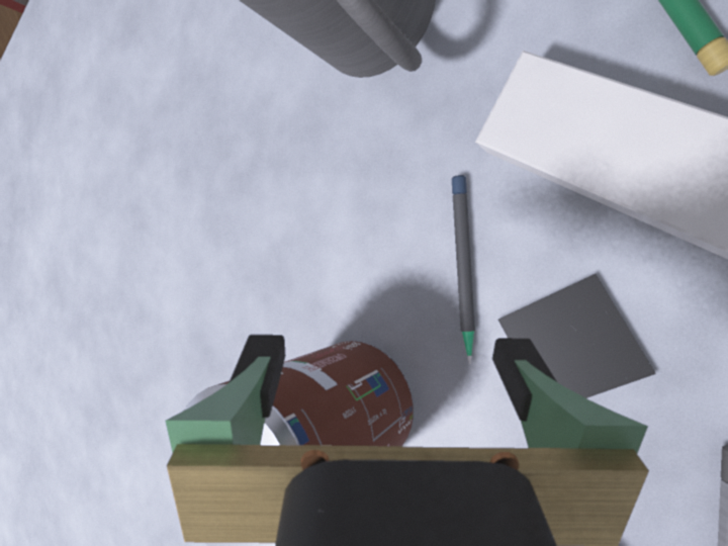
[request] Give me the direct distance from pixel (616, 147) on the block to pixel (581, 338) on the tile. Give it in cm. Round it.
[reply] 9
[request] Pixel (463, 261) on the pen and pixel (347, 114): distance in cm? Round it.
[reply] 12
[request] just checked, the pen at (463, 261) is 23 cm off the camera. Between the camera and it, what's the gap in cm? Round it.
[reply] 23
